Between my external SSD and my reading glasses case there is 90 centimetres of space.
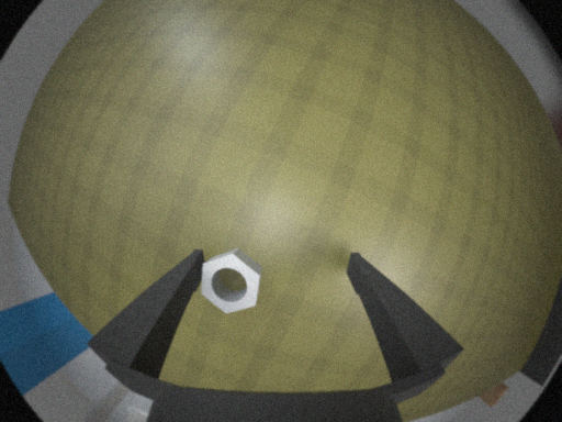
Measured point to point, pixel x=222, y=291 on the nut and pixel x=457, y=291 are 23.8 centimetres apart.
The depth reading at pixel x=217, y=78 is 14.1 centimetres.
